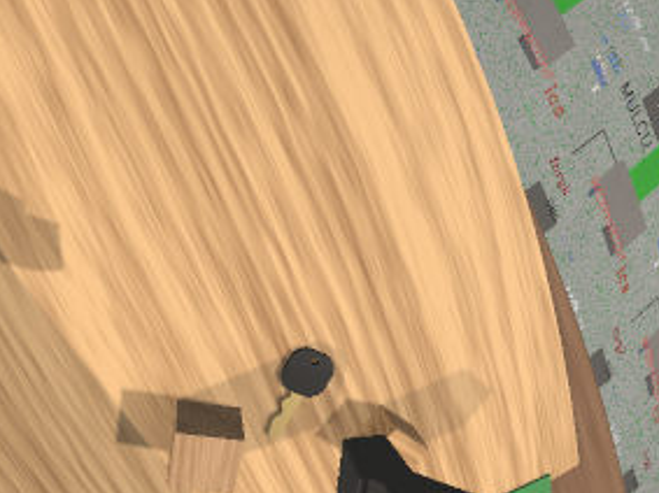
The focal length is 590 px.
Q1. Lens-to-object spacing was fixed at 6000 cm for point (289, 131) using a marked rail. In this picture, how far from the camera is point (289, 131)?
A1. I think there's been a mix-up: it looks like 25 cm, not 6000 cm.

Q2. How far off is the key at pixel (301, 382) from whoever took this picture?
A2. I'd estimate 27.6 cm.

